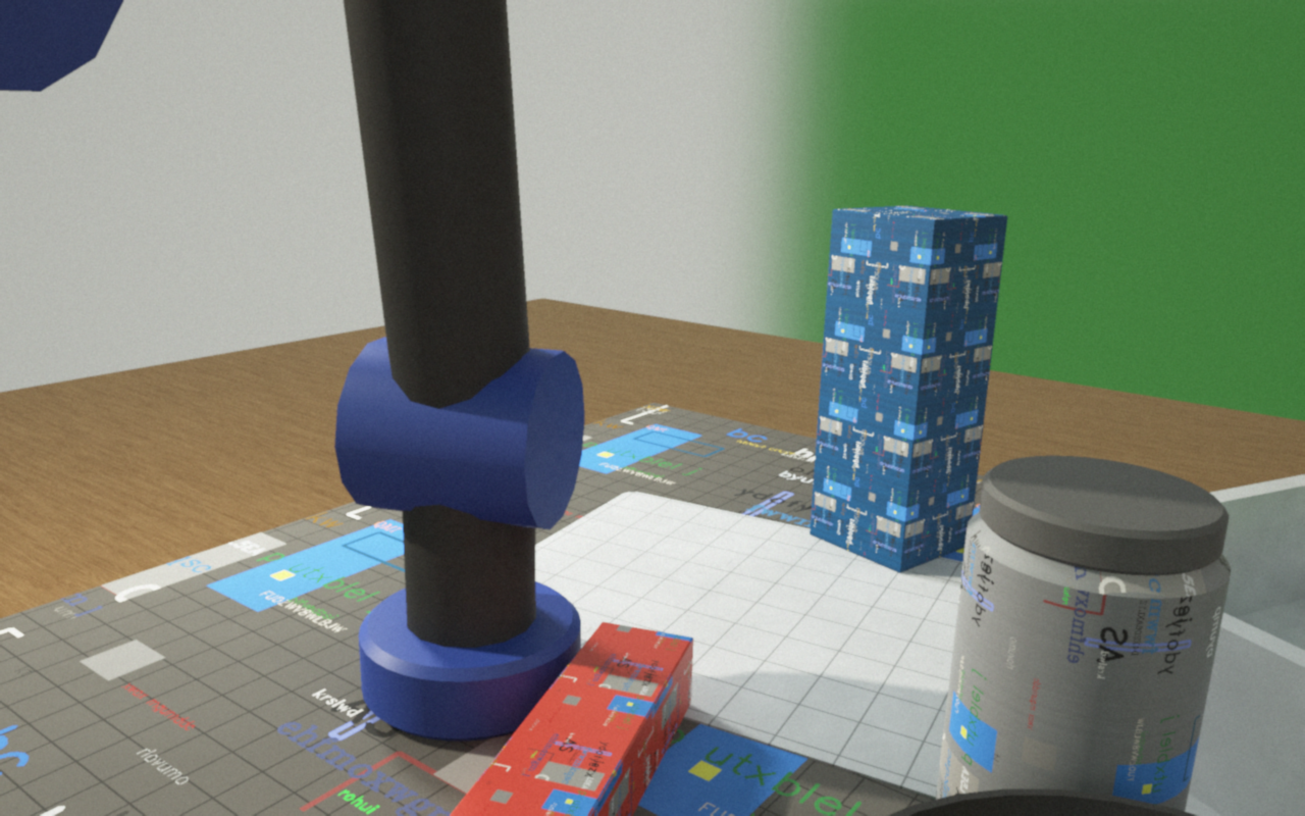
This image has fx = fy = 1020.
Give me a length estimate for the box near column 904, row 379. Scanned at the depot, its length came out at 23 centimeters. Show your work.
Actual size ≈ 23.0 cm (given)
So the length is 23.0 cm.
